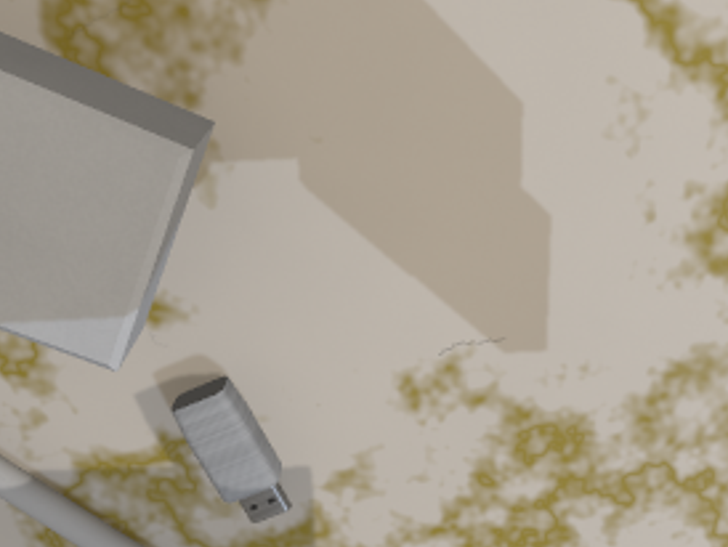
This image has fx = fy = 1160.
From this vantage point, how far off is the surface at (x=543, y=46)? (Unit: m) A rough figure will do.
0.19
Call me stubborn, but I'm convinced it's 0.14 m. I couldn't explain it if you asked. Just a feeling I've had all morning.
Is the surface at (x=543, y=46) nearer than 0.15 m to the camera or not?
No.
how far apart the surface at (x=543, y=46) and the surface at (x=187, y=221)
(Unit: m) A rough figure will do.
0.07
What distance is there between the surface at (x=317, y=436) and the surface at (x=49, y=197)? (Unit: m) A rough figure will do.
0.06
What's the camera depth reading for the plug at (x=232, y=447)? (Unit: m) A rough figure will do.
0.21
